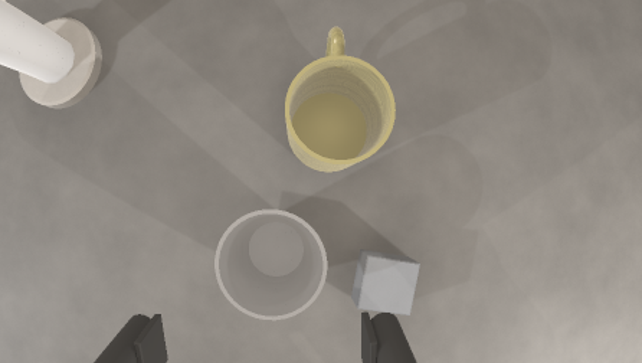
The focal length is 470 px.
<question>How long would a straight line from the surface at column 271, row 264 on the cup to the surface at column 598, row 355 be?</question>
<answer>around 38 cm</answer>
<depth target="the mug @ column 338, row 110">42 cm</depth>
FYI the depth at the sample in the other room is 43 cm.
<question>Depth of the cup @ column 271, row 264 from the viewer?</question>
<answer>around 41 cm</answer>
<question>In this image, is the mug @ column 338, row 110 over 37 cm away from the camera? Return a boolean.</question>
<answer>true</answer>
